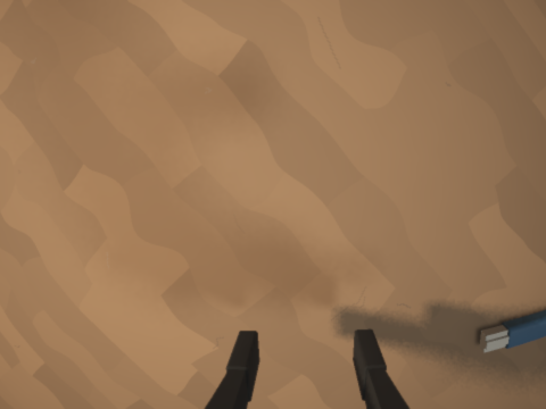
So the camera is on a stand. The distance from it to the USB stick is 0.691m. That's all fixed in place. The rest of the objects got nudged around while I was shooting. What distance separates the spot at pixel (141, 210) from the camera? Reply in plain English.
It's roughly 0.169m from the lens.
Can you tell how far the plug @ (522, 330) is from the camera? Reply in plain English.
Approximately 0.152m.
